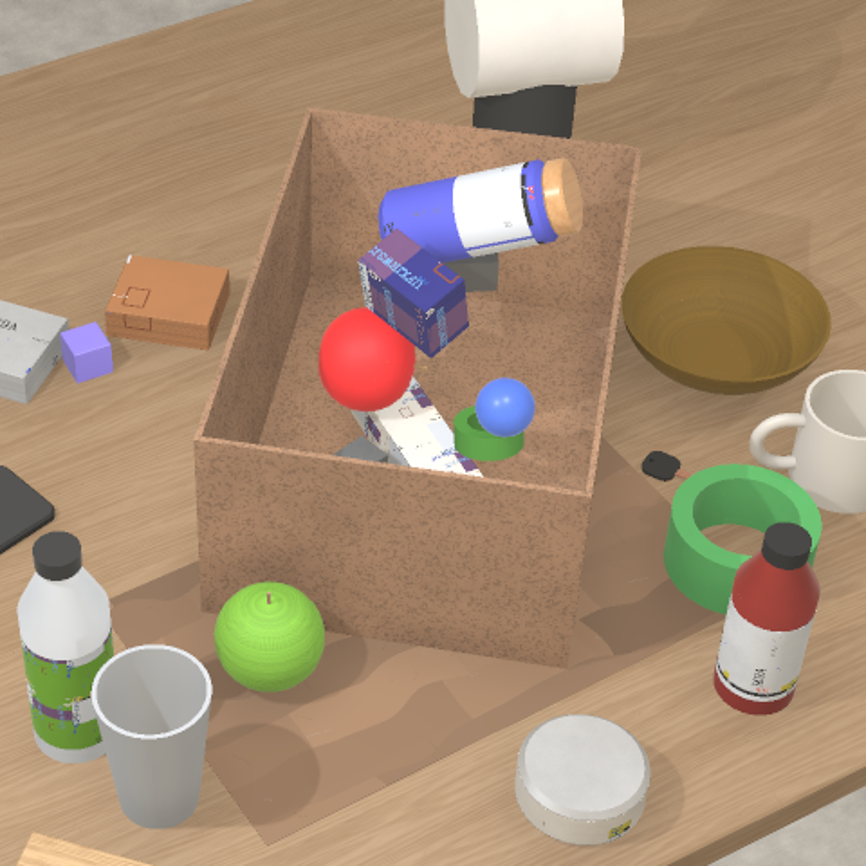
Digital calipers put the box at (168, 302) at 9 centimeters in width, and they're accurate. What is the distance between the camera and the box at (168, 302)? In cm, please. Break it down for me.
Real size = 9.0 cm (your figure)
Endpoints: (113, 294), (222, 310)
Apparent size = sqrt((222 - 113)^2 + (310 - 294)^2) = 110 px
Focal length: about 2110 px
Depth = focal length * real size / apparent size = 2110 * 9.0 / 110 = 172.6 cm
